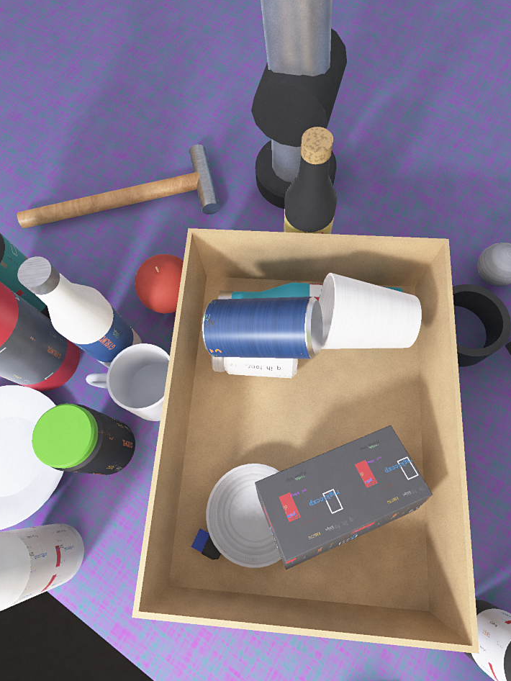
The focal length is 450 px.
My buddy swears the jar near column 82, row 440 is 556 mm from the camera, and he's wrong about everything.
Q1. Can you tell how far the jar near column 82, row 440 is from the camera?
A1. 443 mm from the camera.

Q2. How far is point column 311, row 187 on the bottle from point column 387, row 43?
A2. The distance is about 488 mm.

